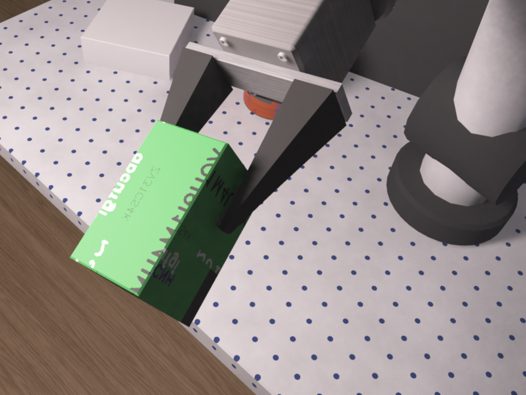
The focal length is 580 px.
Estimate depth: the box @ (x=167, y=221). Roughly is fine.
24 cm.
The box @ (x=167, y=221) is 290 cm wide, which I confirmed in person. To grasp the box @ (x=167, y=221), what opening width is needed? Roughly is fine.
I think there's been a mix-up: it looks like 6 cm, not 290 cm.
